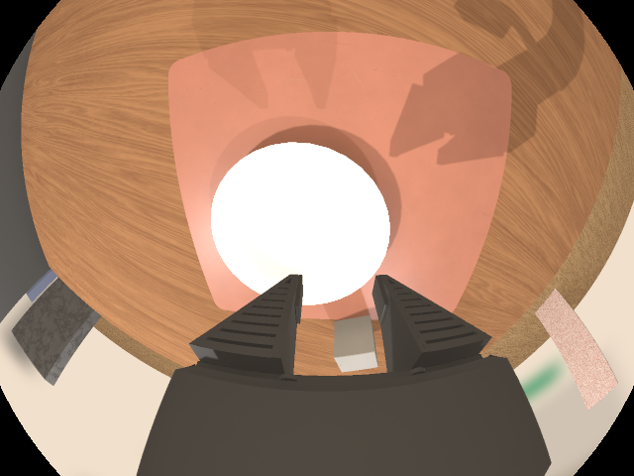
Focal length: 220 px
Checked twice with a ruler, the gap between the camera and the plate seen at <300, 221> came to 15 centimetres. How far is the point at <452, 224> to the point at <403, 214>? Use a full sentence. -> Between the point at <452, 224> and the point at <403, 214>, the distance is 4.3 centimetres.
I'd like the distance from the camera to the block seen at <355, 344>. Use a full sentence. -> Along the camera's viewing axis, the block seen at <355, 344> is 17.2 centimetres out.
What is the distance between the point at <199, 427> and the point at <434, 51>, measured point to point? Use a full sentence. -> Measured point to point, the point at <199, 427> and the point at <434, 51> are 18.9 centimetres apart.
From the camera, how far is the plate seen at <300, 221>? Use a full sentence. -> The z-distance from the camera to the plate seen at <300, 221> is 15 centimetres.
